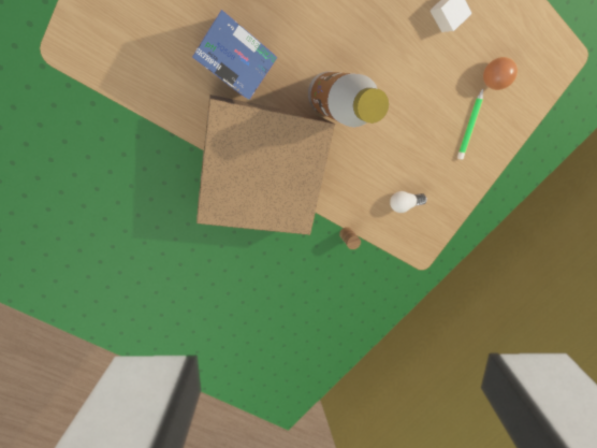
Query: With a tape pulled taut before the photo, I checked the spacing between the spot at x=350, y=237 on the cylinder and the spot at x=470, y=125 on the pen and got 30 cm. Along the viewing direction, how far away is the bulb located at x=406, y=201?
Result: 68.7 cm
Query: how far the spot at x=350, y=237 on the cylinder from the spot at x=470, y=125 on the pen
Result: 30 cm
